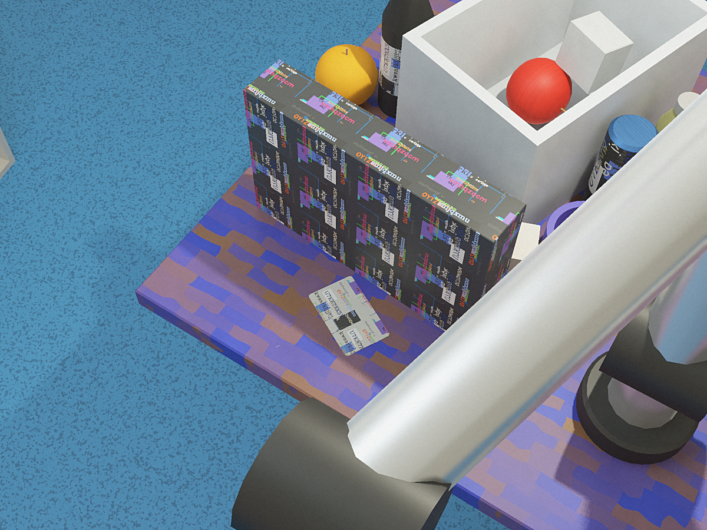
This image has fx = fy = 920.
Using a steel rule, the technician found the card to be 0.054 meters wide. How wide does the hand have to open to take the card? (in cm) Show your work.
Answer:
Real size ≈ 5.4 cm (your figure)
So the width is 5.4 cm.
